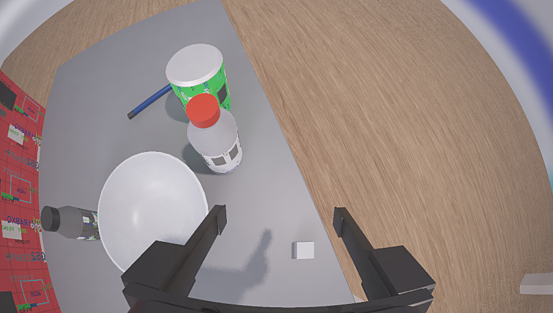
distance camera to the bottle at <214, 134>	19.5 centimeters
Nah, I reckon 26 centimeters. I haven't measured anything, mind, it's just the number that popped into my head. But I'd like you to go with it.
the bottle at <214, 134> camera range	19.5 centimeters
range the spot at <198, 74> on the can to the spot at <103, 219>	22.8 centimeters
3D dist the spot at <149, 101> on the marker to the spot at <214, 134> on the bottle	21.8 centimeters
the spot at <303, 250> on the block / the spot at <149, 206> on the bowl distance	22.6 centimeters
